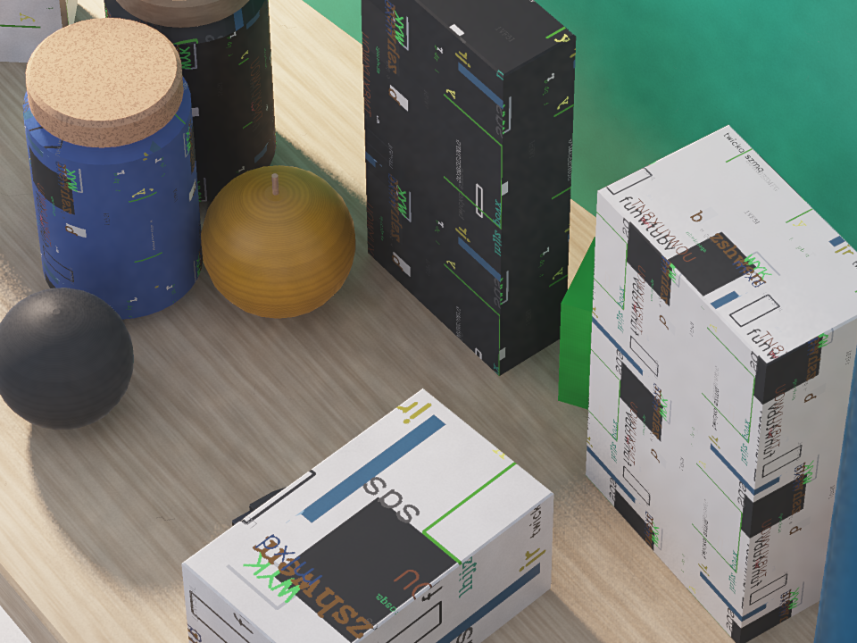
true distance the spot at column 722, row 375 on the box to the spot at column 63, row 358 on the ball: 0.28 m
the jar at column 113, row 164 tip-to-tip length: 0.13 m
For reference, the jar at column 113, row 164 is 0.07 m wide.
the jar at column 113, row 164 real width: 0.07 m
